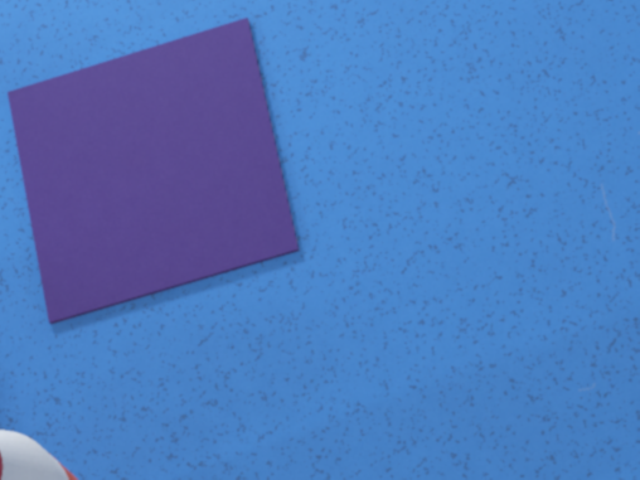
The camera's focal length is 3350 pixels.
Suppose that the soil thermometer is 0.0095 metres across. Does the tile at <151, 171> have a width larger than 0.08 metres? yes
